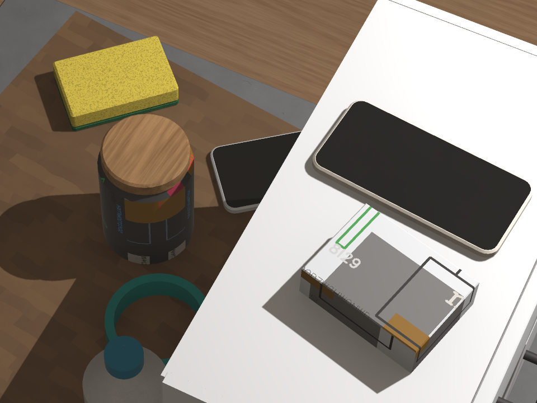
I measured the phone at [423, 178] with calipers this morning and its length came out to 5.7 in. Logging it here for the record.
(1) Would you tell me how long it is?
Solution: 5.7 in
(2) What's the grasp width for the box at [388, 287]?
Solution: ~3.9 in
